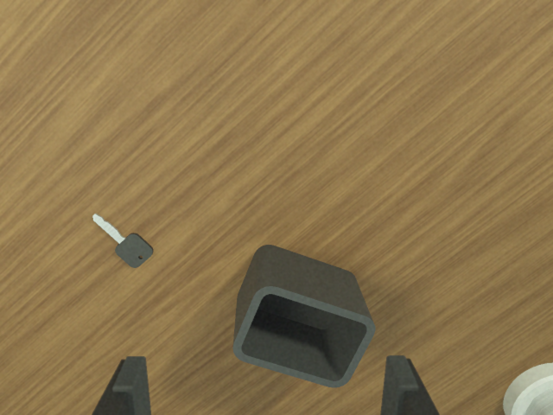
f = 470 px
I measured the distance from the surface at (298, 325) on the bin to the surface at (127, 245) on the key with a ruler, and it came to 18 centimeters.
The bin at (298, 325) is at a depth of 46.1 centimeters.
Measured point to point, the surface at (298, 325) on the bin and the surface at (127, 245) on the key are 18 centimeters apart.
